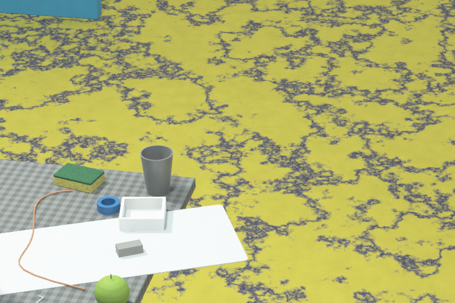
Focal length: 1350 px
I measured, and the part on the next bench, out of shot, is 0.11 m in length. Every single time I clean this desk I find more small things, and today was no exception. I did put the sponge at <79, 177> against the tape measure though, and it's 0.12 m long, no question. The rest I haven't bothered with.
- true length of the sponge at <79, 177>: 0.12 m
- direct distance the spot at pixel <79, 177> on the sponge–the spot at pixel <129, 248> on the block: 0.35 m
